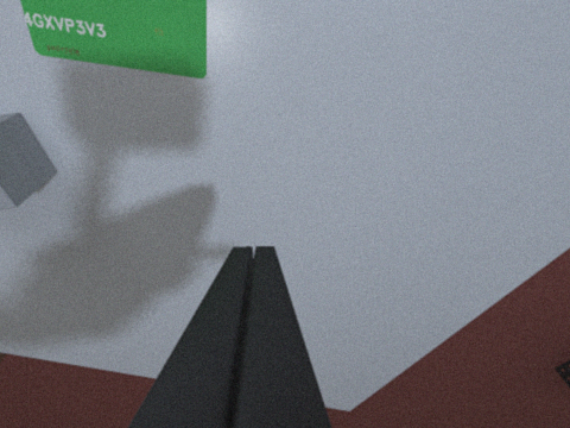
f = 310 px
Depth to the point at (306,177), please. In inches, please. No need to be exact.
8 inches from the camera.

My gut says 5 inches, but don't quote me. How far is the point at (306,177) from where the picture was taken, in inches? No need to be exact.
Roughly 8 inches from the viewpoint.

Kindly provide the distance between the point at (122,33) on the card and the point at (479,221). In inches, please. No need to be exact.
Approximately 10 inches.

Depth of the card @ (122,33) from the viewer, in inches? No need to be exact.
Somewhere near 6 inches.

